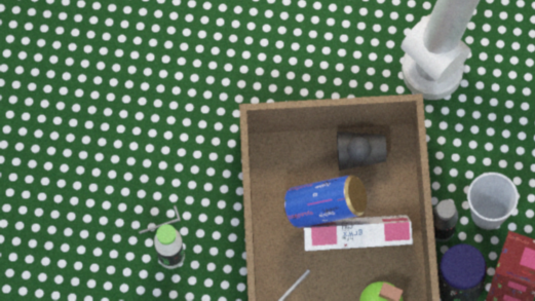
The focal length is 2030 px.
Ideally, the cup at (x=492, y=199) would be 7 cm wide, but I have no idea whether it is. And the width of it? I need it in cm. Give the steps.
Depth ≈ 334.2 cm
Opposite edges: (468, 200), (517, 200)
Apparent size = 517 − 468 = 49 px
Physical size = depth × apparent size ÷ focal length = 334.2 × 49 ÷ 2030 = 8.1 cm
